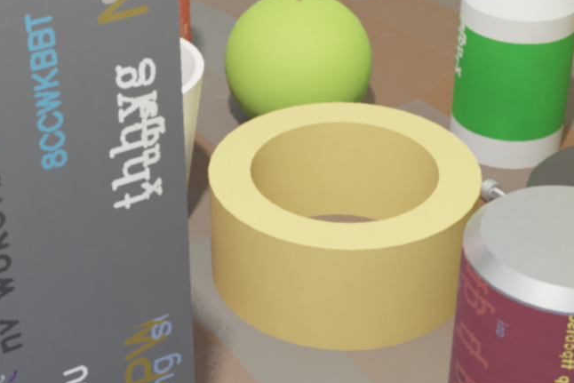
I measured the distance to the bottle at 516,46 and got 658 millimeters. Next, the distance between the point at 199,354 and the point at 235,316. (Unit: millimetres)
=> 31
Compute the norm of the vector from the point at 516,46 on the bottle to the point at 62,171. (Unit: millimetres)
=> 336
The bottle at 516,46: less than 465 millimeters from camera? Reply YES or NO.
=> NO.
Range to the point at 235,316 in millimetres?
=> 589
